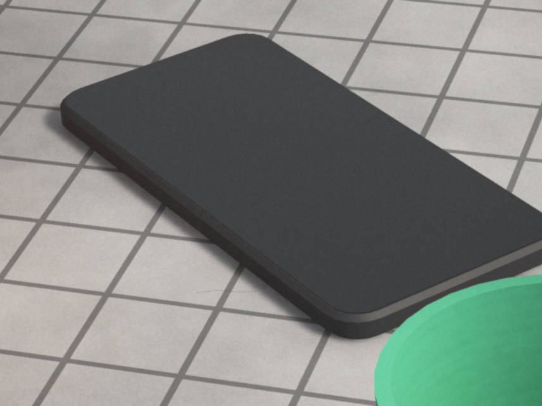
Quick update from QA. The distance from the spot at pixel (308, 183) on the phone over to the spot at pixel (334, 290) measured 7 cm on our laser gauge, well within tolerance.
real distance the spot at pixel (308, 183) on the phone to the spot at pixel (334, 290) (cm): 7
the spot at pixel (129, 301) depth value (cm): 79
